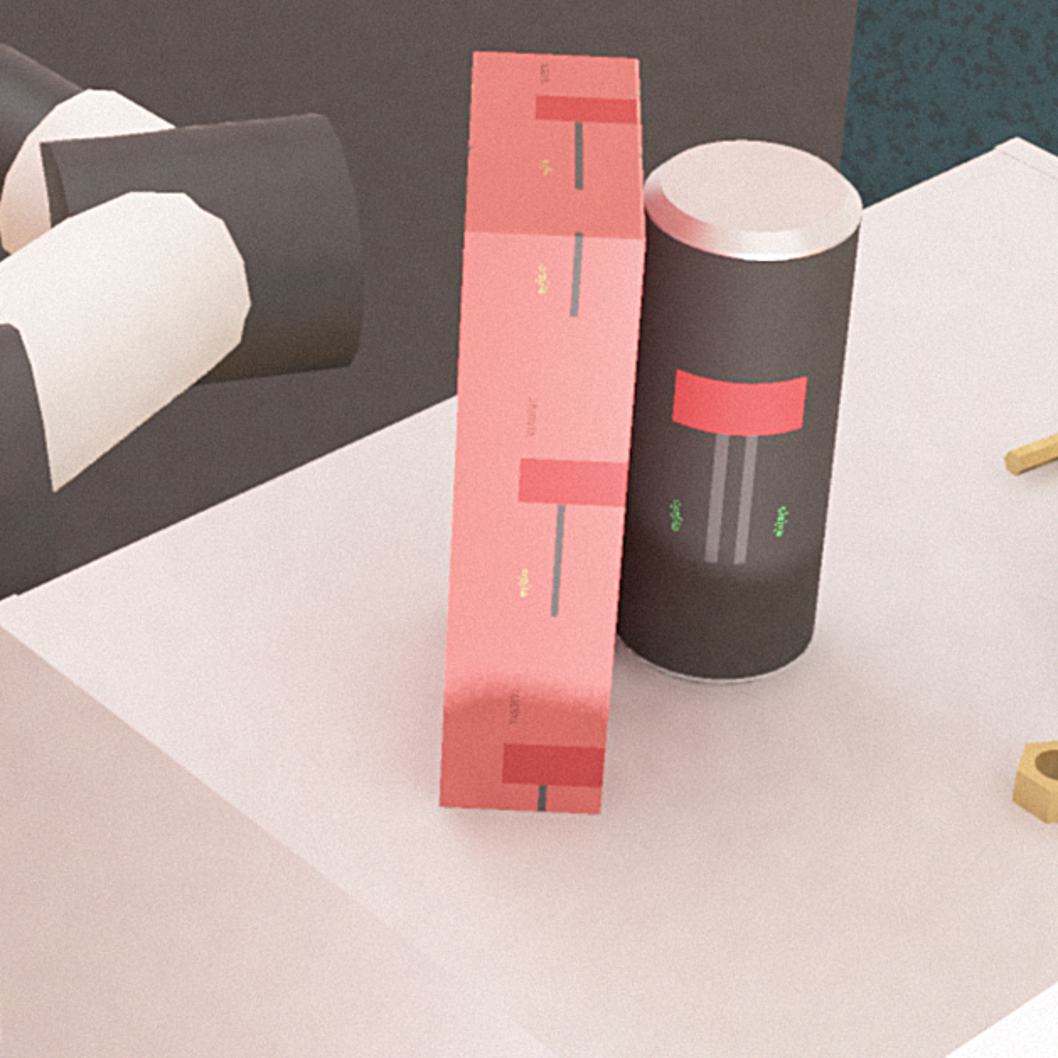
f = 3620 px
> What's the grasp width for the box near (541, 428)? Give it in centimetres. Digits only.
3.9
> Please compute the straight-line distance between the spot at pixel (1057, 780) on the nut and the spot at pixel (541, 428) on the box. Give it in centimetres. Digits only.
16.6
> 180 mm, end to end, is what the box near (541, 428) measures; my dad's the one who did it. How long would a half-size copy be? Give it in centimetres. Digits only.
9
